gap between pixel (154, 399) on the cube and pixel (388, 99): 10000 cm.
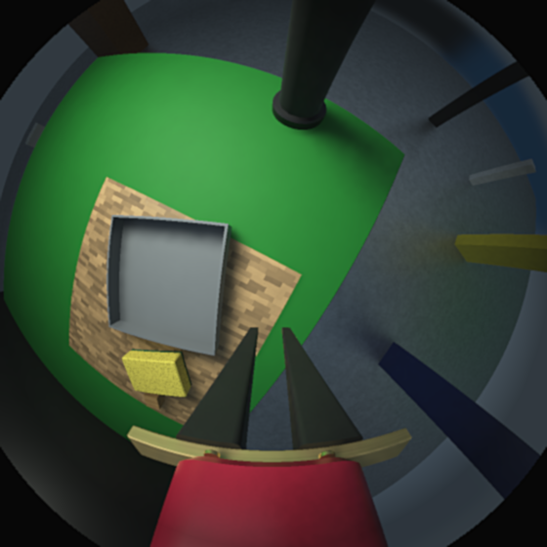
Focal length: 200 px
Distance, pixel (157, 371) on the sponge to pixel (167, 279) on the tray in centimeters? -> Approx. 15.2 cm
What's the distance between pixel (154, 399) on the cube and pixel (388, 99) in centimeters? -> It looks closer to 232.4 cm, so I'd double-check that 10000 cm.
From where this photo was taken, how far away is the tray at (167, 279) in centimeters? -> Approx. 28 cm
